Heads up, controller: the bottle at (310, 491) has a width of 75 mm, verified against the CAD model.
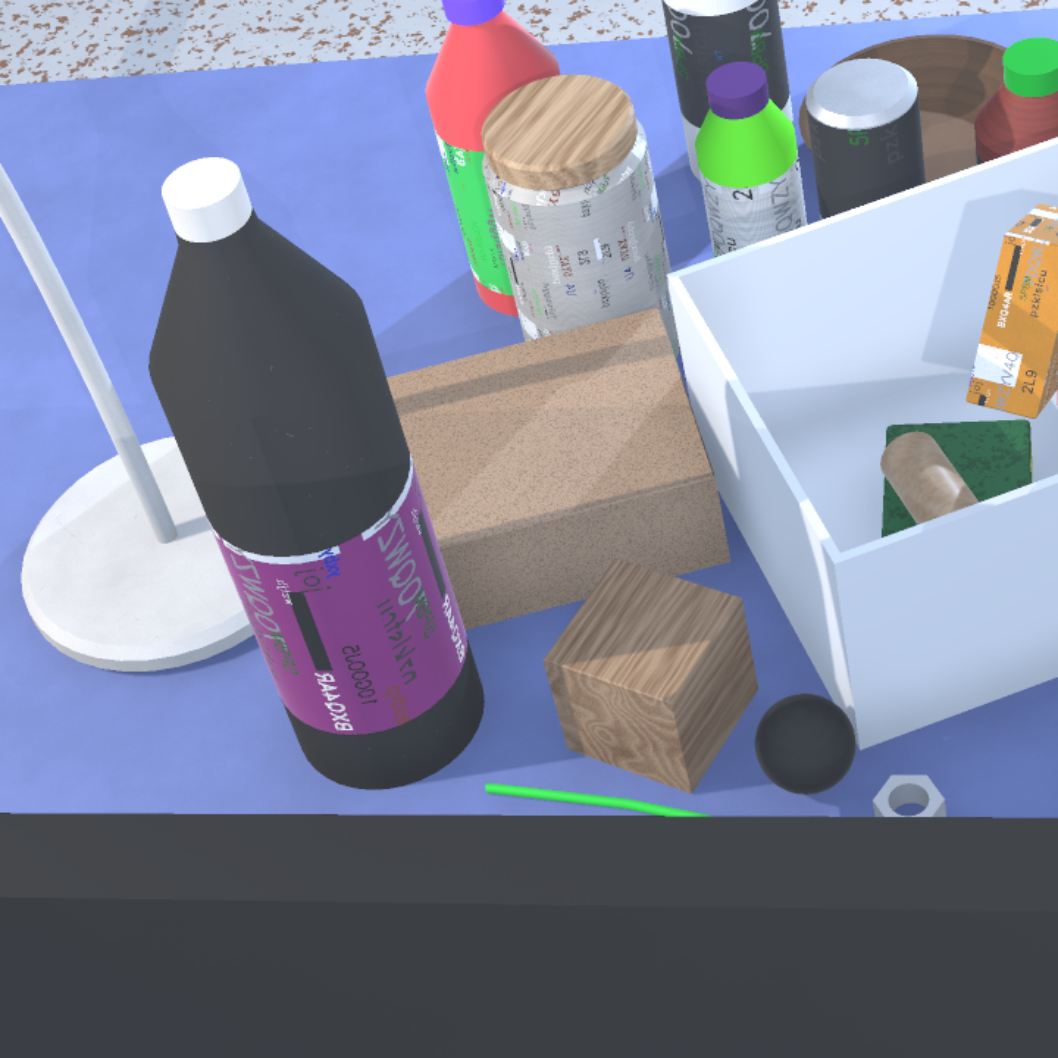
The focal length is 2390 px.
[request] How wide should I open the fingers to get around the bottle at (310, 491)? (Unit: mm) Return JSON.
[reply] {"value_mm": 75}
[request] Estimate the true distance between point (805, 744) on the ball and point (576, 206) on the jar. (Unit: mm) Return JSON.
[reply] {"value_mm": 253}
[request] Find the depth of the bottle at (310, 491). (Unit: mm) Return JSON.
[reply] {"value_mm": 820}
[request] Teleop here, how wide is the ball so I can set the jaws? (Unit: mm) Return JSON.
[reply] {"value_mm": 37}
